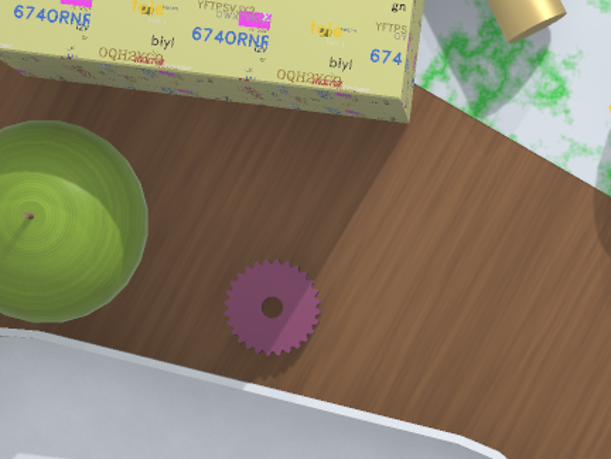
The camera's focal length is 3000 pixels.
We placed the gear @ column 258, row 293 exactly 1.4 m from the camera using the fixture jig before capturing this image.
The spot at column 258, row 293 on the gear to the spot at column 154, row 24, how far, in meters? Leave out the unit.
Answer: 0.158
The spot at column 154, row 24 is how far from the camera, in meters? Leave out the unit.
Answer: 1.305
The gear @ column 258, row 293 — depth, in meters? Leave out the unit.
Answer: 1.4
